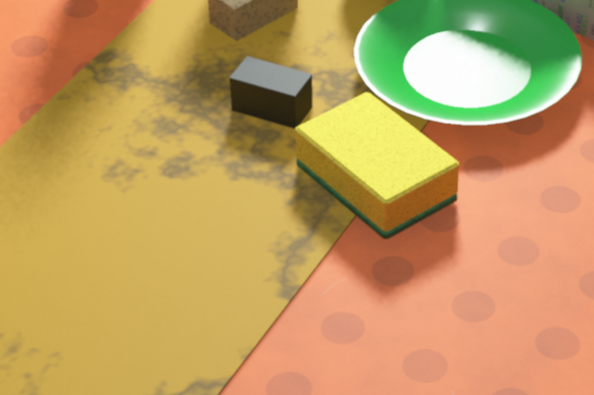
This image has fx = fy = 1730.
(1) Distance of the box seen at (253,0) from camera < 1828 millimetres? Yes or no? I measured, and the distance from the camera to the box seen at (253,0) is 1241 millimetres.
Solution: yes
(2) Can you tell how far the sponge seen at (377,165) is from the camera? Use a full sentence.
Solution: The sponge seen at (377,165) has a depth from the camera of 1095 millimetres.
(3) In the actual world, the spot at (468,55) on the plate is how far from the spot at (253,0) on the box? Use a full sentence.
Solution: Taking depth into account, the spot at (468,55) on the plate and the spot at (253,0) on the box are 160 millimetres apart.
